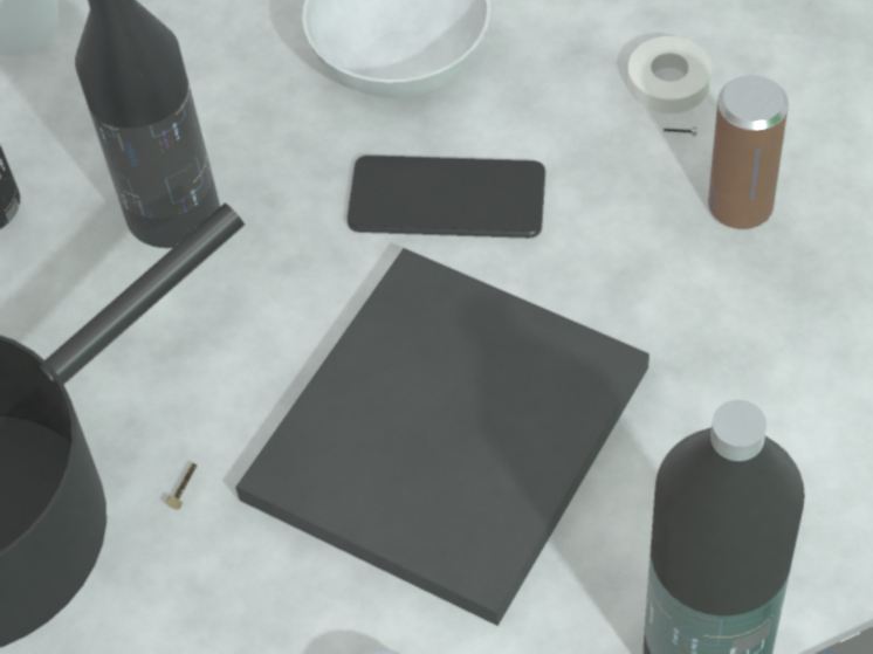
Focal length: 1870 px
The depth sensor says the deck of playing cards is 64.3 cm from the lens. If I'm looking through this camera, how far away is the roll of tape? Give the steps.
Real size ≈ 6.8 cm
Edges: (629, 74), (710, 74)
Size in pixels = 710 − 629 = 81 px
Distance from the camera = focal length × real size / size in pixels = 1870 × 6.8 / 81 = 157.0 cm
